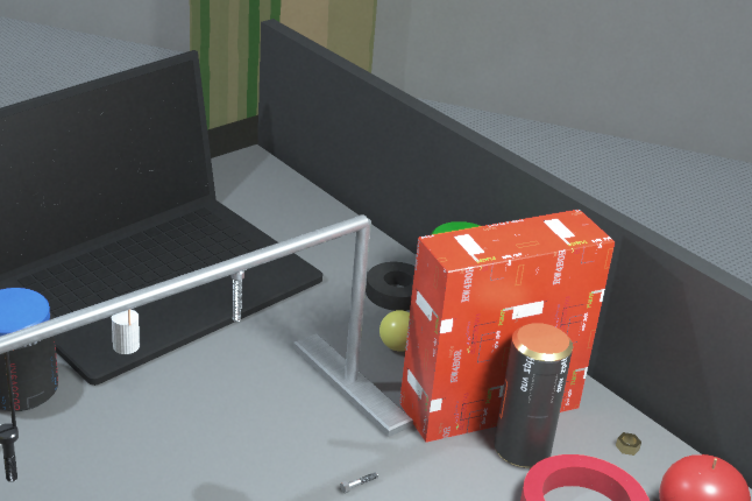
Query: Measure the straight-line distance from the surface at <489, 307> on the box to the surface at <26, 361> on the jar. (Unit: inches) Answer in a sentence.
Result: The segment joining the surface at <489, 307> on the box and the surface at <26, 361> on the jar has a length of 17.2 inches.
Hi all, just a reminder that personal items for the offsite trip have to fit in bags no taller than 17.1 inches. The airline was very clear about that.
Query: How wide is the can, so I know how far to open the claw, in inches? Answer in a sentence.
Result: The can measures 2 inches across.
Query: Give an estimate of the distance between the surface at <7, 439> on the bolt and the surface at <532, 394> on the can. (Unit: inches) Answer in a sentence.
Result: The 3D distance between the surface at <7, 439> on the bolt and the surface at <532, 394> on the can comes to 18.1 inches.
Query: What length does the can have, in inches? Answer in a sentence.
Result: The overall length of the can works out to 5.5 inches.
